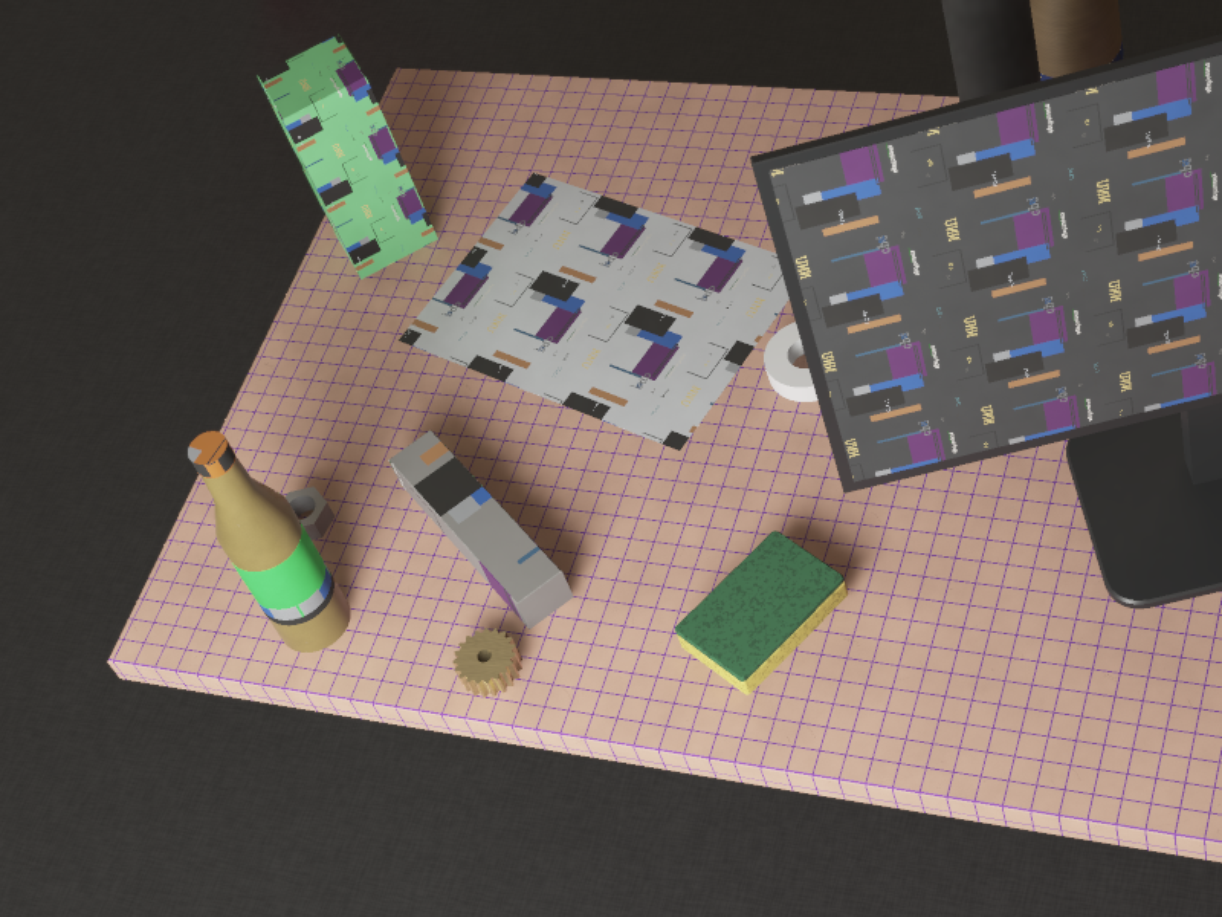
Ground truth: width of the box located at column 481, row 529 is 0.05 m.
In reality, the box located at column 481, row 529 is 0.05 m wide.
